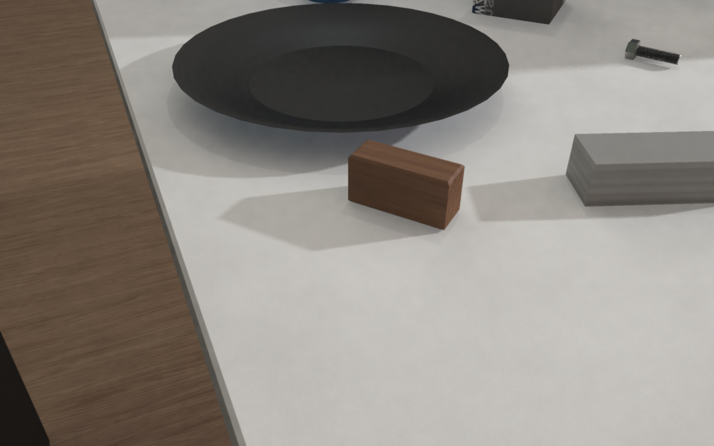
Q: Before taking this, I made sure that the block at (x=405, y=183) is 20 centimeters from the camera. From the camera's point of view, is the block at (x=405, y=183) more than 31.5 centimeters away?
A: no
